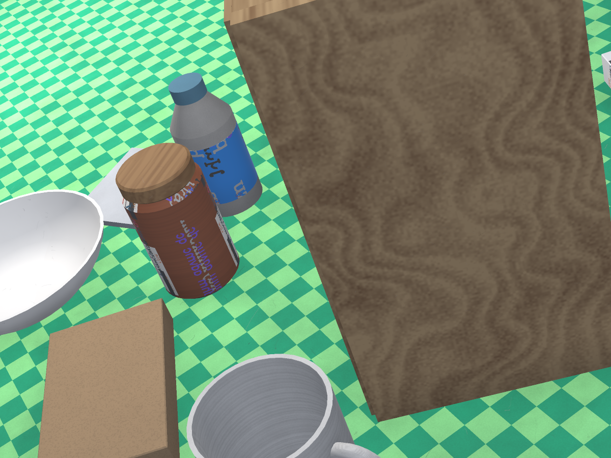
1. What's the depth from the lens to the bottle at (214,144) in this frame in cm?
~84.5 cm.
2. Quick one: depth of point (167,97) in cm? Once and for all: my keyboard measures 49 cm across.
~109.6 cm.
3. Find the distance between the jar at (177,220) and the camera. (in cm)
~75.9 cm.
